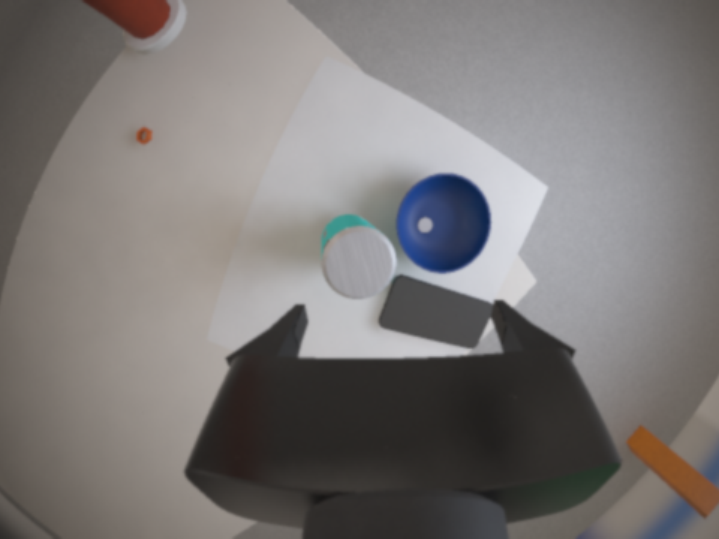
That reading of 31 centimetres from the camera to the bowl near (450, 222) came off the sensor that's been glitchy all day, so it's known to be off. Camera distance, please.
Approximately 40.2 centimetres
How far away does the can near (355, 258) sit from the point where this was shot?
Approximately 27.8 centimetres
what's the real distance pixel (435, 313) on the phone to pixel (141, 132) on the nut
Approximately 45.7 centimetres
